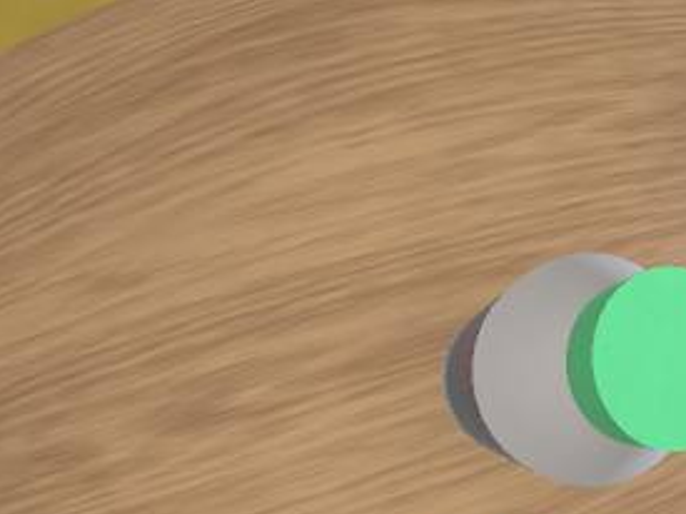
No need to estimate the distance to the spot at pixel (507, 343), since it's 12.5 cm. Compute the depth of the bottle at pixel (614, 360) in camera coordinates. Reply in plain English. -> The camera sees the bottle at pixel (614, 360) at a depth of 9 cm.
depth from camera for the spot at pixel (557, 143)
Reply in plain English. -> The depth of the spot at pixel (557, 143) is 24.4 cm.
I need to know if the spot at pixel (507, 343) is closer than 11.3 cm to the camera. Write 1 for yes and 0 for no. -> 0
